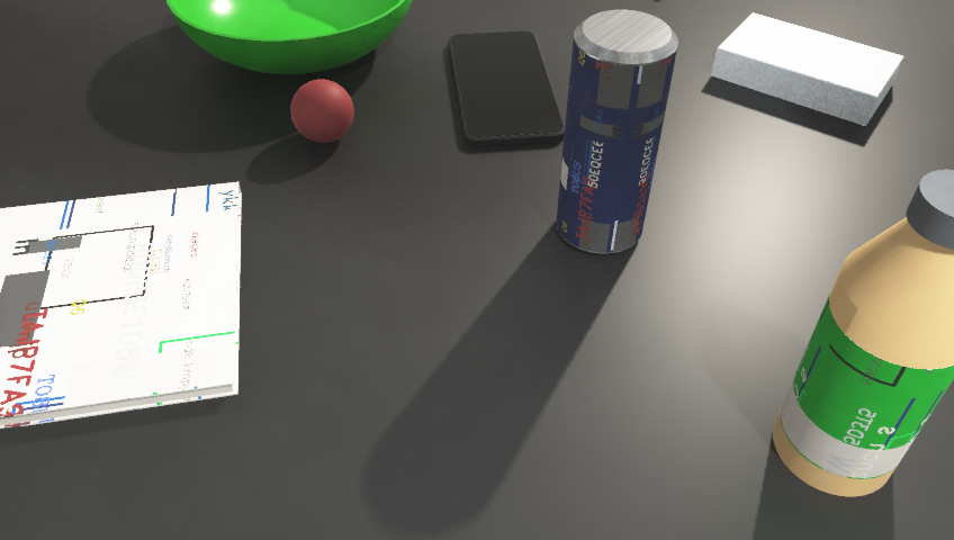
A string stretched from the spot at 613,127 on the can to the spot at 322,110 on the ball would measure 21.2 centimeters.
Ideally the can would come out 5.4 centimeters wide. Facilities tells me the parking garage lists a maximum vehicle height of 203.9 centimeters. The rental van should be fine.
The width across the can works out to 5.1 centimeters.
